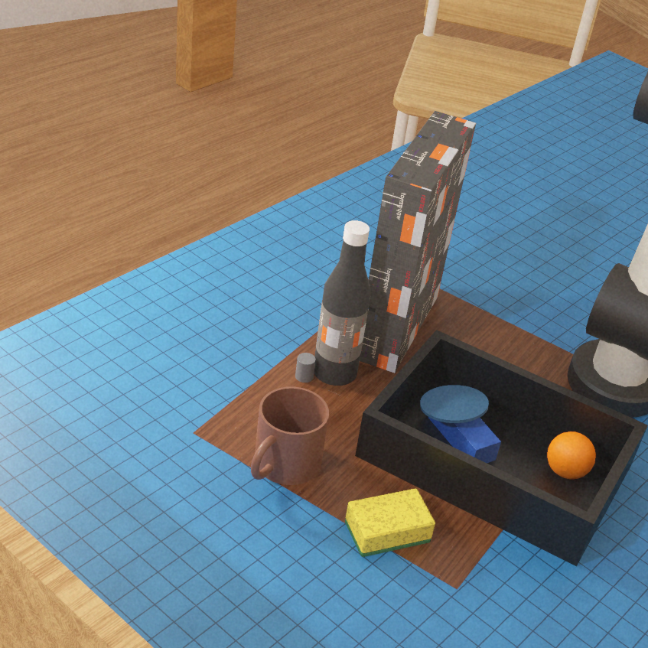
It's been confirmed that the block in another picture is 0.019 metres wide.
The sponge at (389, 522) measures 0.06 metres across.
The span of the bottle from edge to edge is 0.06 metres.
